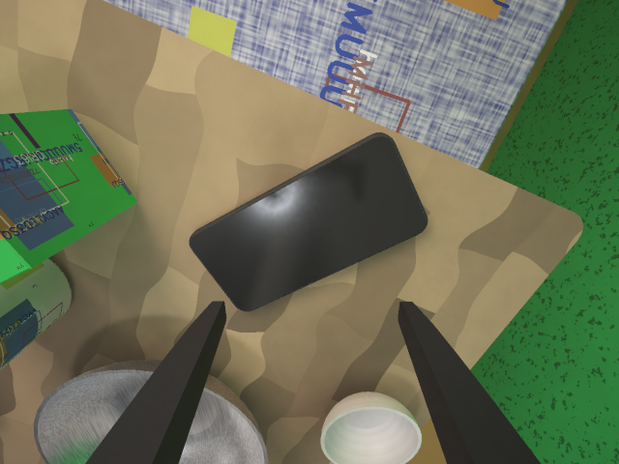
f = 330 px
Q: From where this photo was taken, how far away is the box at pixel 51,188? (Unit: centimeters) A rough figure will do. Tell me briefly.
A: Roughly 17 cm.
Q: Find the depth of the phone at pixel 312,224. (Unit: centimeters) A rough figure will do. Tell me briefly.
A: That's 23 cm.
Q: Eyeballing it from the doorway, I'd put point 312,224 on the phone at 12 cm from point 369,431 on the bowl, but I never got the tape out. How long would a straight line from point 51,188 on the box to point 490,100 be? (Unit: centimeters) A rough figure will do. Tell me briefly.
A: It's about 26 cm.
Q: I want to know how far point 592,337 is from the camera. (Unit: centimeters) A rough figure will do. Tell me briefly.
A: Point 592,337 sits about 46 cm away.
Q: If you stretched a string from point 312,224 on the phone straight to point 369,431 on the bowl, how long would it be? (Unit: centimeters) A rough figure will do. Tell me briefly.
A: approx 22 cm
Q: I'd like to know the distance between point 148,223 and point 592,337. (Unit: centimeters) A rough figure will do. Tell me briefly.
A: About 58 cm.
